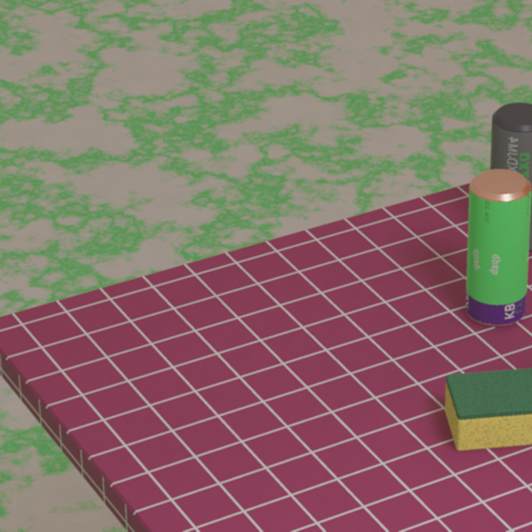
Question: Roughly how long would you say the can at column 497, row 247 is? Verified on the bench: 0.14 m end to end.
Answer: 0.14 m

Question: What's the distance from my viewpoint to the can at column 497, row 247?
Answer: 2.05 m

